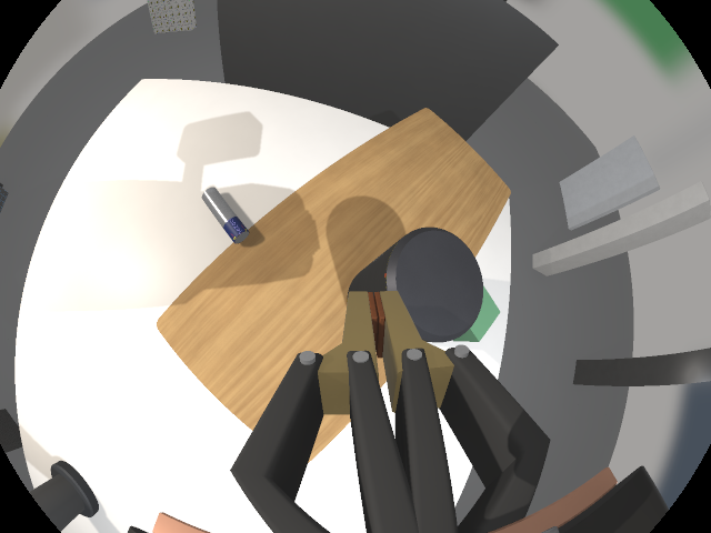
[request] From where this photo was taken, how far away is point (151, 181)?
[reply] ~21 cm.
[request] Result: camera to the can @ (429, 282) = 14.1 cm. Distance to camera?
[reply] 14.1 cm.
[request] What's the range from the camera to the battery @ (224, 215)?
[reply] ~20.9 cm.
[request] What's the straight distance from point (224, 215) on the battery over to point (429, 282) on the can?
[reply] ~19 cm.
